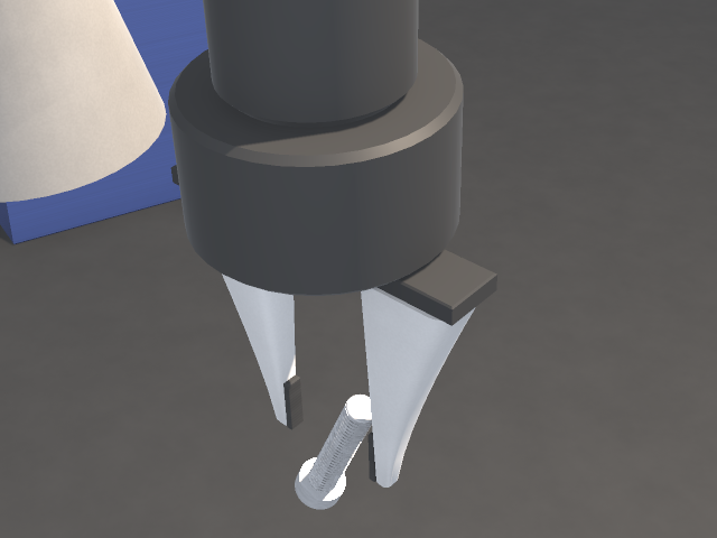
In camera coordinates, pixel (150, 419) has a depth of 1502 millimetres.
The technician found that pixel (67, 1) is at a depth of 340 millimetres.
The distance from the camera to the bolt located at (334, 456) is 363 millimetres.
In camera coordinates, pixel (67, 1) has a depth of 340 millimetres.
